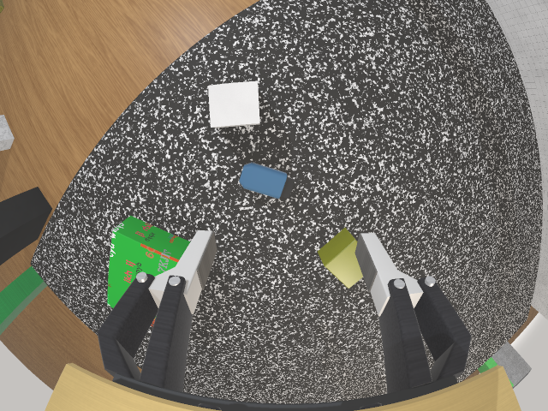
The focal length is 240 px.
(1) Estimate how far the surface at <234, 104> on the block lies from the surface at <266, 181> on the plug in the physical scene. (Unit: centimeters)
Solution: 7.4 centimeters
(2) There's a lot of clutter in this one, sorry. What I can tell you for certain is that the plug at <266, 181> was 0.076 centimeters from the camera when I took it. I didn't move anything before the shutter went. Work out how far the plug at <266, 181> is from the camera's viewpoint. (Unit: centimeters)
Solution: That 0.076 centimeters doesn't fit this picture. I'd estimate 21.3 centimeters.
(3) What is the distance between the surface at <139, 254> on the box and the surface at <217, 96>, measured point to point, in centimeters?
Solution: 16 centimeters
